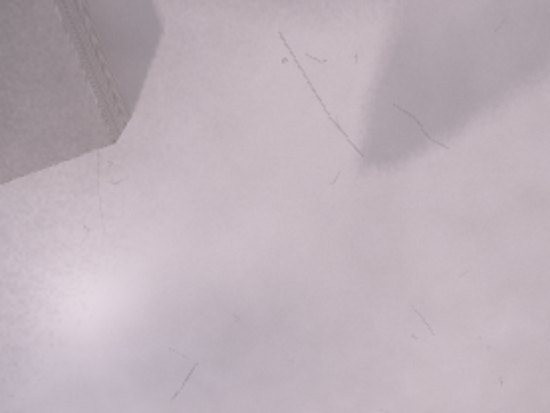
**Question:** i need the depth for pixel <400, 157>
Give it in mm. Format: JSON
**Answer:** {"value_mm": 178}

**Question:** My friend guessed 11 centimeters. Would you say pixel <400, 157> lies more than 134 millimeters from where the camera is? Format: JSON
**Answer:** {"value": true}

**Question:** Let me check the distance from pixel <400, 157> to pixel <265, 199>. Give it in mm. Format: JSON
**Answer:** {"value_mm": 40}

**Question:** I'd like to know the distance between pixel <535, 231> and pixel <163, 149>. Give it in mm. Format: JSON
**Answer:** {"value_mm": 114}

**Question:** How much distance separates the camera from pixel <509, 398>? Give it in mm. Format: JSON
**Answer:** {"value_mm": 213}

